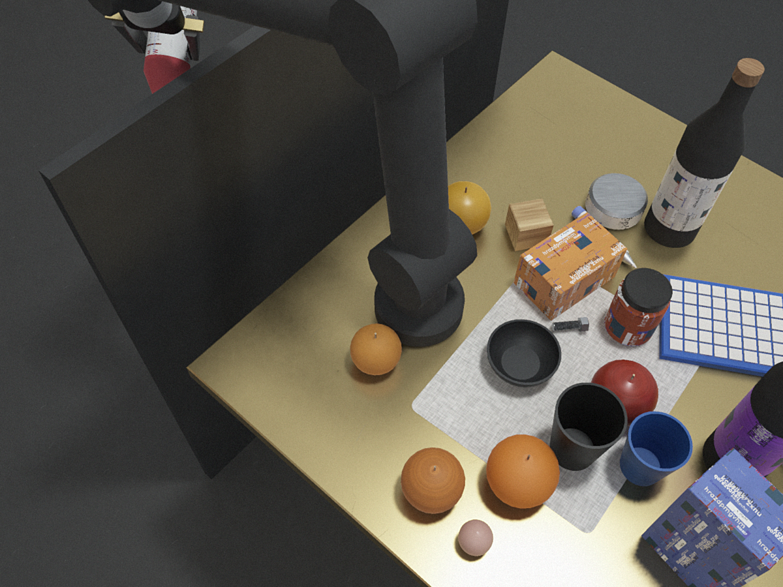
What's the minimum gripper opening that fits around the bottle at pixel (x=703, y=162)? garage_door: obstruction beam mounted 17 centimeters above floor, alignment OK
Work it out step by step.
Distance ≈ 99.8 cm
Edges: (681, 137), (734, 166)
Size in pixels = √((734 - 681)² + (166 - 137)²) = 60 px
Focal length ≈ 790 px
Physical size = distance · size in pixels / focal length = 99.8 · 60 / 790 = 7.6 cm
